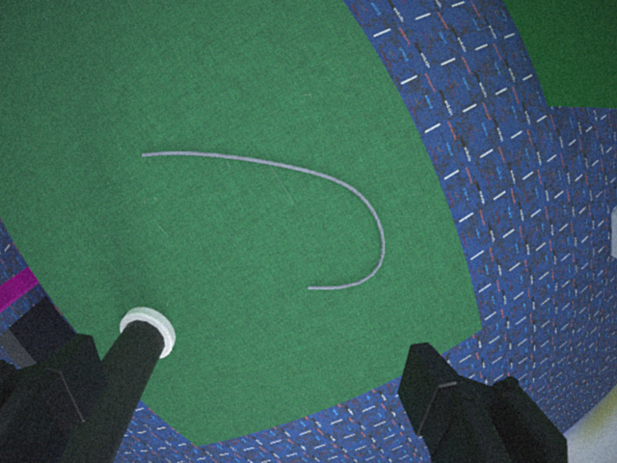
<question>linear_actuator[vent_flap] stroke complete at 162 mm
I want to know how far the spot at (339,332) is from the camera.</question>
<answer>around 437 mm</answer>
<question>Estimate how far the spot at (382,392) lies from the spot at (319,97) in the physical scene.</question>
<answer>around 1689 mm</answer>
